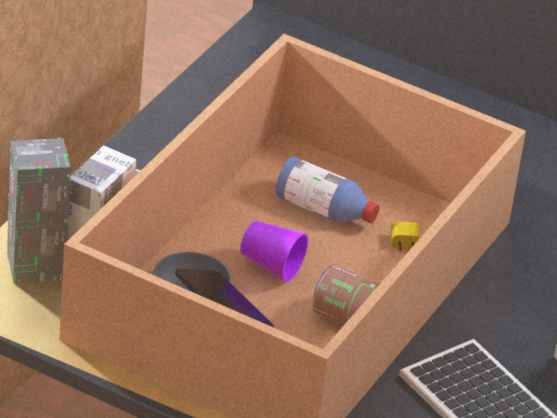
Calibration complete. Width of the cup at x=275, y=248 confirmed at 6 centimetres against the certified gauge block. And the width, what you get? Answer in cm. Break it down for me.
True span = 6.0 cm (given)
No estimate is needed, so the answer is 6.0 cm.
